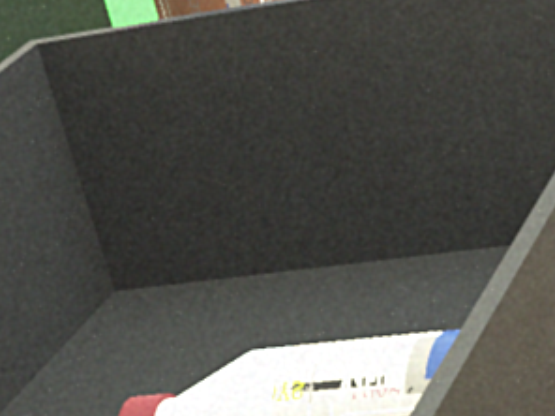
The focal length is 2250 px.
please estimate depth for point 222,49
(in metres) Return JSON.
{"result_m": 0.934}
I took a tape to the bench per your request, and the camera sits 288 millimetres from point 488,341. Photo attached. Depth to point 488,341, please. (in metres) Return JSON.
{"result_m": 0.288}
